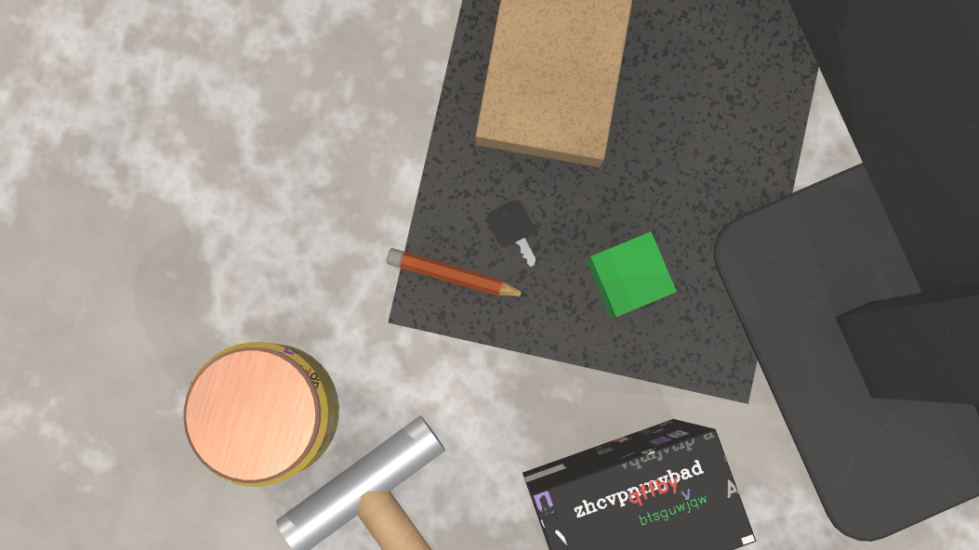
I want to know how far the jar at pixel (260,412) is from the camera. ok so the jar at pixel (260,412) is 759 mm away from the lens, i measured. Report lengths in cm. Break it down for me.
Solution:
Distance from the camera = 75.9 cm (given)
Answer: 75.9 cm
